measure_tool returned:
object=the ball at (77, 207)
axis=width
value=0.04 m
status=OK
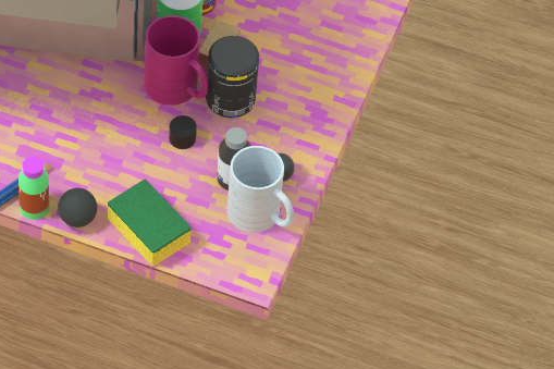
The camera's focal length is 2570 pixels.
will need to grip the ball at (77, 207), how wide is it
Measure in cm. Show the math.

Physical span ≈ 4.0 cm (as stated)
So the width is 4.0 cm.
